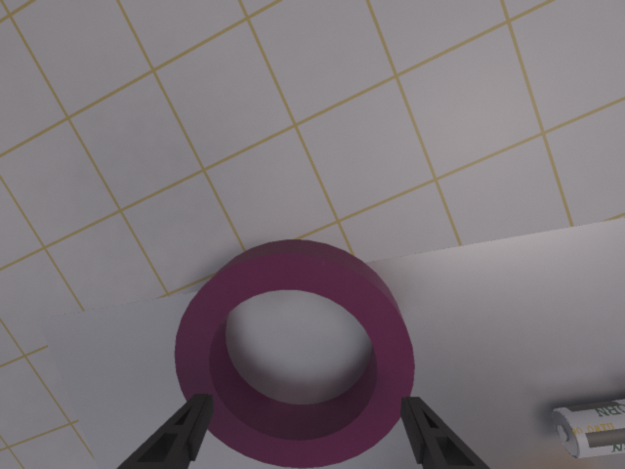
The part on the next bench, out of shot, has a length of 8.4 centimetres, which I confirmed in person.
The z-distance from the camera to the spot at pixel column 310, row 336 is 17.7 centimetres.
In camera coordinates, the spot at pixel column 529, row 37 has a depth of 14 centimetres.
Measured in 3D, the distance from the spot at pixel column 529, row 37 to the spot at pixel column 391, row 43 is 5.5 centimetres.
